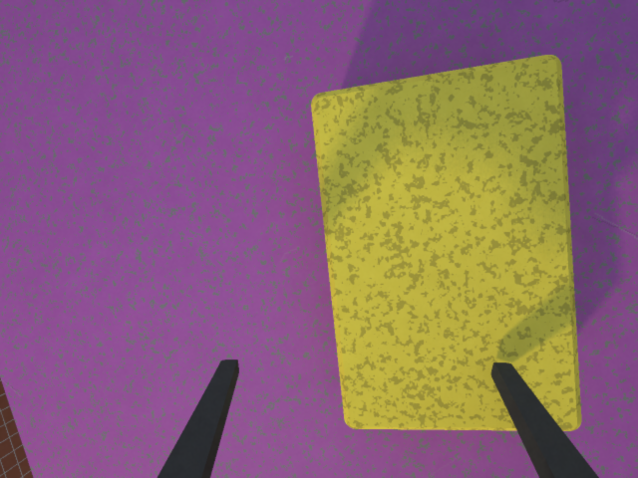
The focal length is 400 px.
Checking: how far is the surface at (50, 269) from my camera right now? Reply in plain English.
The camera depth at the surface at (50, 269) is 19 cm.
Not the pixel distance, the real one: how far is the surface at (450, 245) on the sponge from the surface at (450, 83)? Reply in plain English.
The straight-line distance between the surface at (450, 245) on the sponge and the surface at (450, 83) is 4.8 cm.
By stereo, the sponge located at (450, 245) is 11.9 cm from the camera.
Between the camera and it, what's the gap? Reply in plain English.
Seen from the camera, the sponge located at (450, 245) lies at a depth of 11.9 cm.
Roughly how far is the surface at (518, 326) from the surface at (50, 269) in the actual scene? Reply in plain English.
Measured in 3D, the distance from the surface at (518, 326) to the surface at (50, 269) is 20.2 cm.
